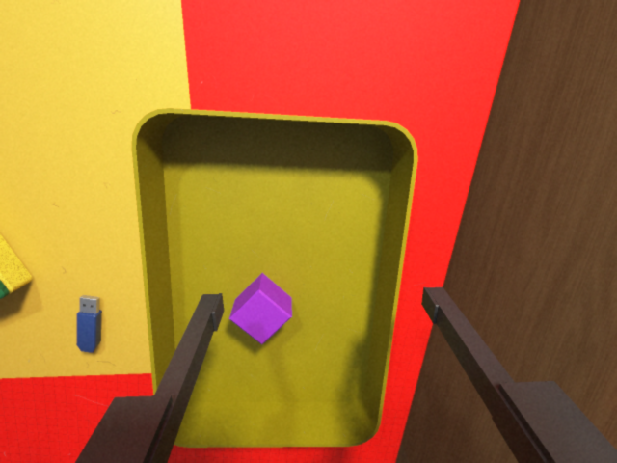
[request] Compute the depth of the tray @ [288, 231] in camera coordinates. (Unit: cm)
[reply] 25 cm
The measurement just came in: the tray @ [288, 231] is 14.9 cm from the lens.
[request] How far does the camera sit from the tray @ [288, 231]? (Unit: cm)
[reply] 14.9 cm
